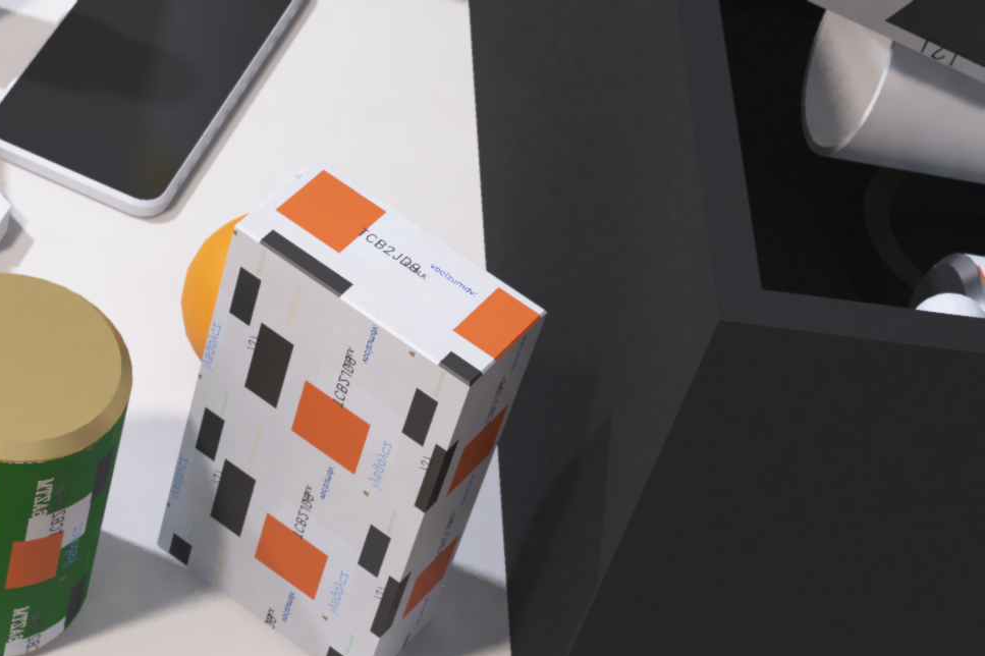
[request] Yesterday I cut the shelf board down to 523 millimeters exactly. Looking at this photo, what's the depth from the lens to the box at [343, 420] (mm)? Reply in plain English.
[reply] Relative to the camera, the box at [343, 420] sits at a depth of 851 millimeters.
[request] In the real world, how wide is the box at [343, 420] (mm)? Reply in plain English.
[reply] The width of the box at [343, 420] is 94 millimeters.
